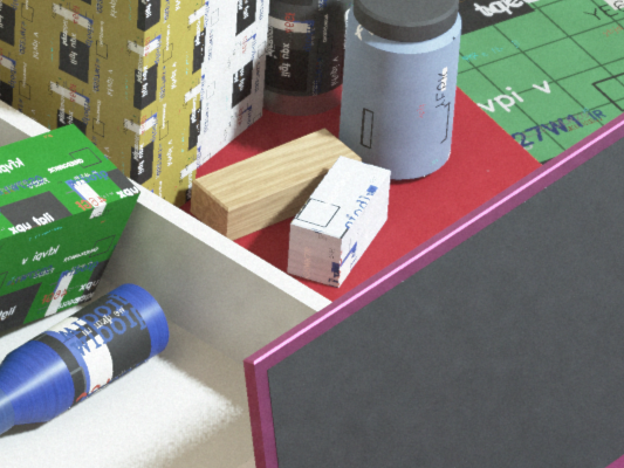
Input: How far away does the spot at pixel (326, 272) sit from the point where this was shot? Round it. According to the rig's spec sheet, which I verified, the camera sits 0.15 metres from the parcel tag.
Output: approx. 3.6 metres
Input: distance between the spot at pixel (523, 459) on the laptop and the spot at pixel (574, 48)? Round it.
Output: approx. 2.1 metres
